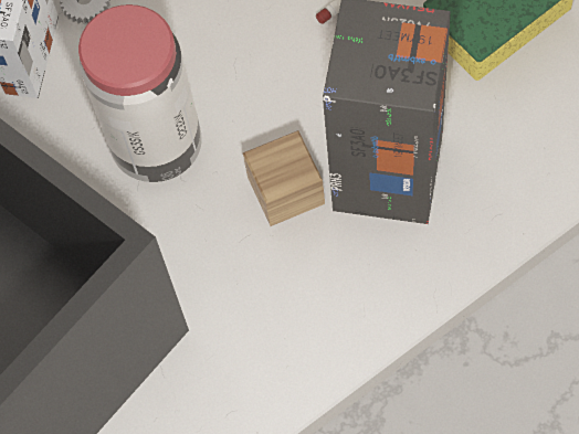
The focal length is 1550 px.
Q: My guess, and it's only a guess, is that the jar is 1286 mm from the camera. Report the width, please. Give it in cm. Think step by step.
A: Depth: about 106.3 cm
Edge pixels: (93, 105), (188, 81)
Apparent size = sqrt((188 - 93)^2 + (105 - 81)^2) = 98 px
True size = depth * apparent size / focal length = 106.3 * 98 / 1550 = 6.7 cm
